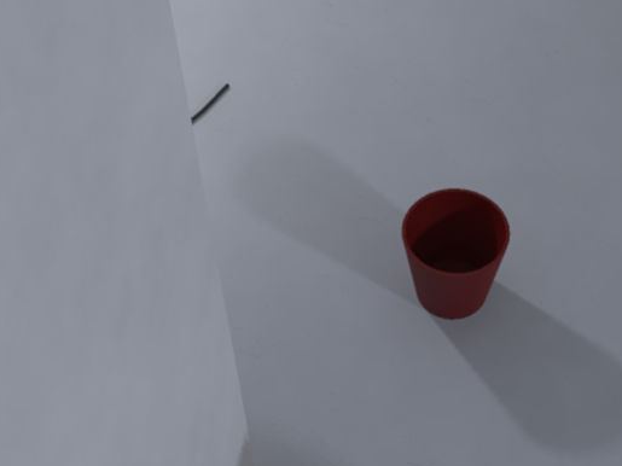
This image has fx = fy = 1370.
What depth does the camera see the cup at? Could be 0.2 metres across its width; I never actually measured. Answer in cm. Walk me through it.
Actual span ≈ 8.7 cm
Opposite edges: (401, 231), (497, 271)
Apparent span = √((497 - 401)² + (271 - 231)²) = 104 px
Distance from the camera = focal length · actual span / apparent span = 1370 · 8.7 / 104 = 114.6 cm
